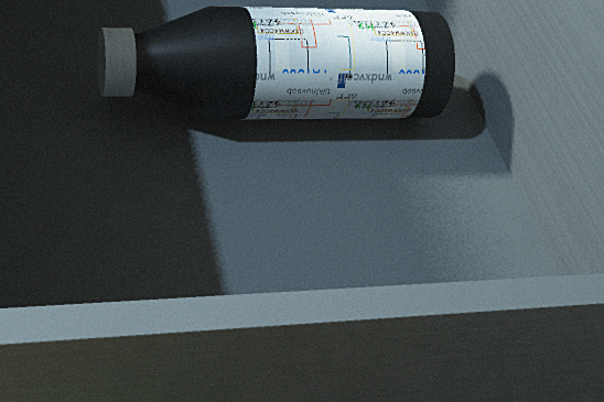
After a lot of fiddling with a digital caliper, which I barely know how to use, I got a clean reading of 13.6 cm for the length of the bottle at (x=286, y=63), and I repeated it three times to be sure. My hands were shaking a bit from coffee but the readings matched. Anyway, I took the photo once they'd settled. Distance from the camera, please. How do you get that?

Physical size ≈ 13.6 cm (given)
Edge pixels: (98, 62), (454, 62)
Size in pixels = 454 - 98 = 356 px
Focal length ≈ 1010 px
Depth = focal length · physical size / size in pixels = 1010 · 13.6 / 356 = 38.6 cm
